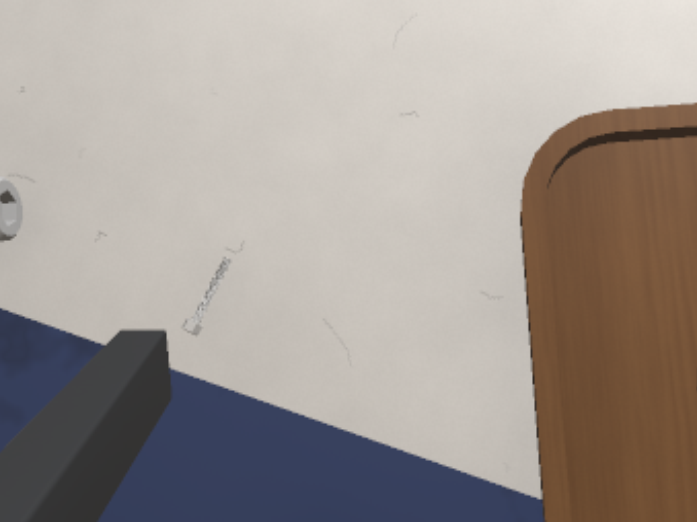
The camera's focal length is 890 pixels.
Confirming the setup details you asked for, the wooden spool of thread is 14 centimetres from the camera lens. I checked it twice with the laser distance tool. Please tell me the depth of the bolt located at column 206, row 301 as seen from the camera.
25.8 centimetres.
